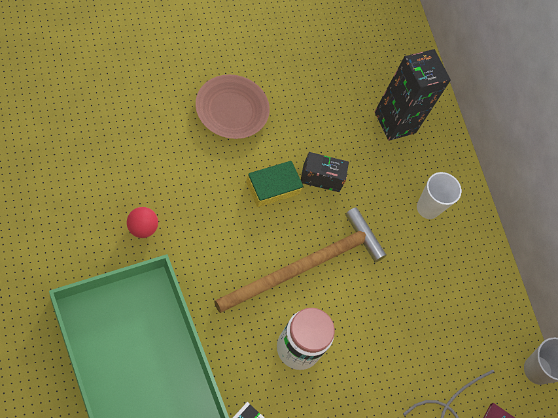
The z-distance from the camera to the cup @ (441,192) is 1.67 m.
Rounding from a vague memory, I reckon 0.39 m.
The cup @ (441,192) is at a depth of 1.67 m.
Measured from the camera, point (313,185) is 1.67 m away.
